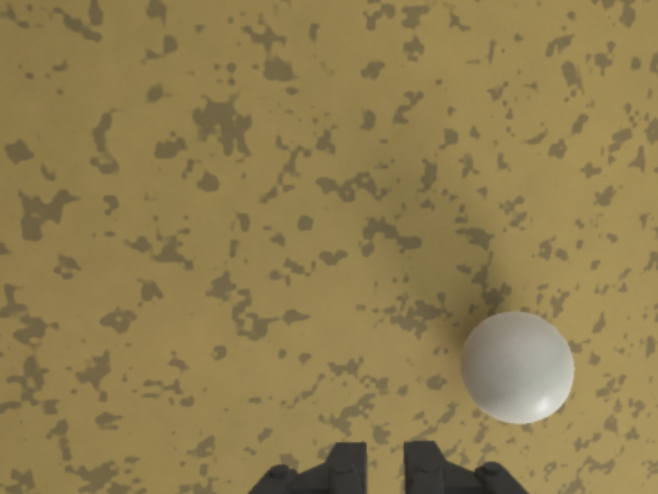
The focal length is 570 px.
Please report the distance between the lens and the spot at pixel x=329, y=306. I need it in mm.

About 215 mm.

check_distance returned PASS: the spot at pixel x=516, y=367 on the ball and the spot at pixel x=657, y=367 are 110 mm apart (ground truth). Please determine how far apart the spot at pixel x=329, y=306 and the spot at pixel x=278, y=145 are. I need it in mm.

About 61 mm.

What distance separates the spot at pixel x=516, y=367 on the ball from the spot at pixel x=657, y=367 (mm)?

110 mm.

